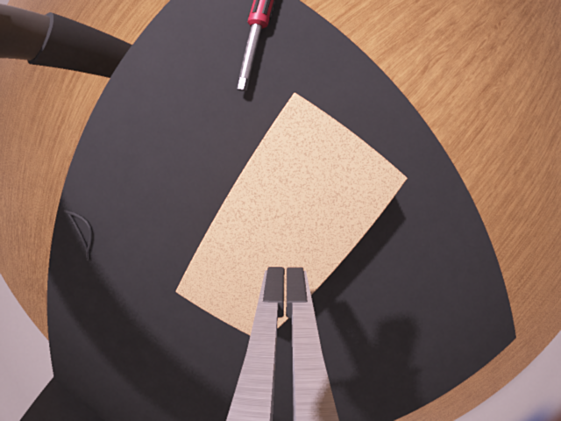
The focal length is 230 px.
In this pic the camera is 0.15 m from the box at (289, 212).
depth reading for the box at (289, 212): 0.15 m.
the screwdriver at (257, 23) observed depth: 0.15 m.
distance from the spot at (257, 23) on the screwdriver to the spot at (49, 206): 1.98 m.
